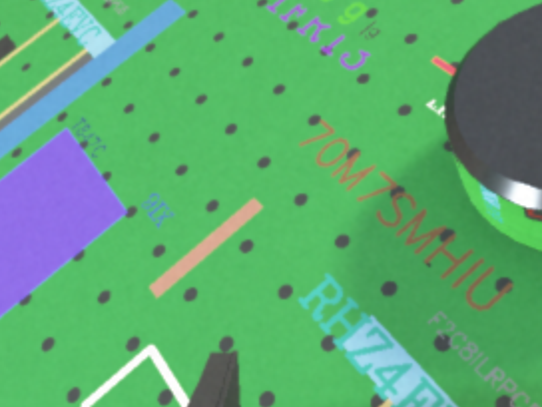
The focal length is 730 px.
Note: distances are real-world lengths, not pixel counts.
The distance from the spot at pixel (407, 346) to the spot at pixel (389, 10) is 15.2 centimeters.
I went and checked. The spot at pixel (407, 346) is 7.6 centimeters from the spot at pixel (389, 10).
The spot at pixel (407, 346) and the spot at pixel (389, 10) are 7.6 centimeters apart.
